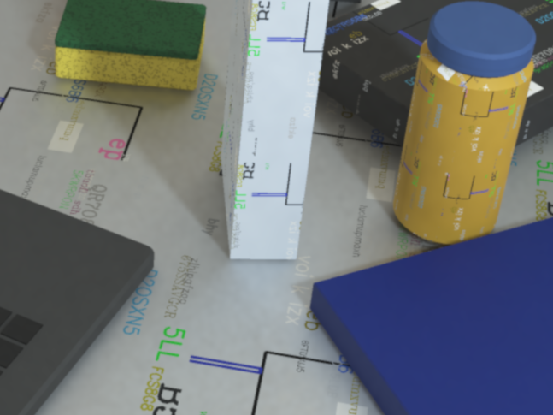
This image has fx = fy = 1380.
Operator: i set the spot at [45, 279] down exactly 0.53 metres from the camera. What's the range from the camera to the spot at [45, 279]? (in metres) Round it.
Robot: 0.53 metres
